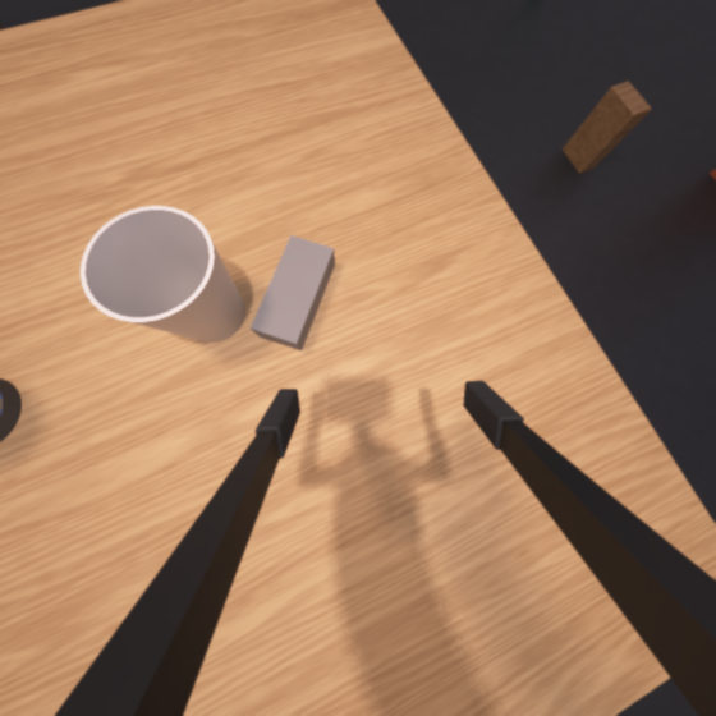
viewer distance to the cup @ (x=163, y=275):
24.9 cm.
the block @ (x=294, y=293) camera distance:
26.4 cm.
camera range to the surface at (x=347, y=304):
29.5 cm.
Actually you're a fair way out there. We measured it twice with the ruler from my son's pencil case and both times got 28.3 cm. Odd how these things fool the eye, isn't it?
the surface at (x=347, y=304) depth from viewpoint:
28.3 cm.
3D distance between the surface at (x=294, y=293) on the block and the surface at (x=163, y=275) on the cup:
11.3 cm.
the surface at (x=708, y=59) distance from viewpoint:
130 cm.
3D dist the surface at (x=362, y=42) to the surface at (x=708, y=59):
214.4 cm.
